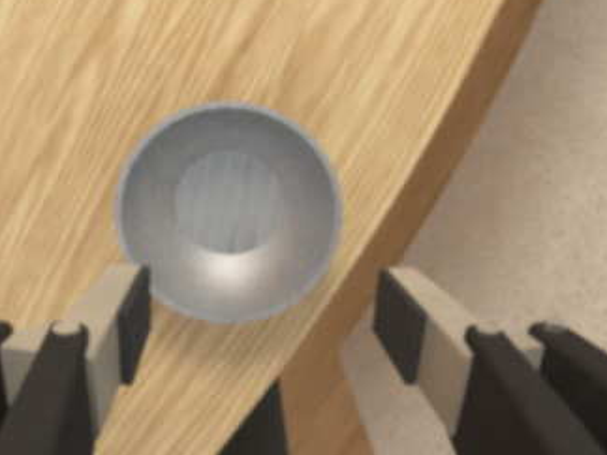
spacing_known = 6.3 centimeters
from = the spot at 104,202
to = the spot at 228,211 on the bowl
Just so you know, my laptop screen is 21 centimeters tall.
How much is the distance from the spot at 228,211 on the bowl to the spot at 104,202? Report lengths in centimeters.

6.3 centimeters, going by the figure you gave.

